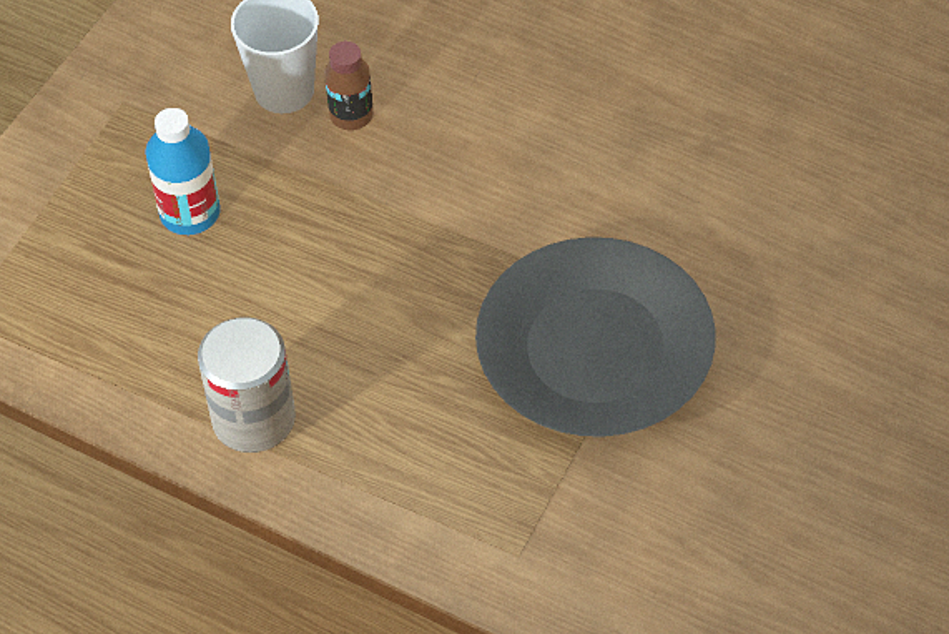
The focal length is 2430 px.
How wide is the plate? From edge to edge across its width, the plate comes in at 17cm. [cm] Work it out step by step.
Real span ~ 17.0 cm (given)
No estimate is needed, so the answer is 17.0 cm.
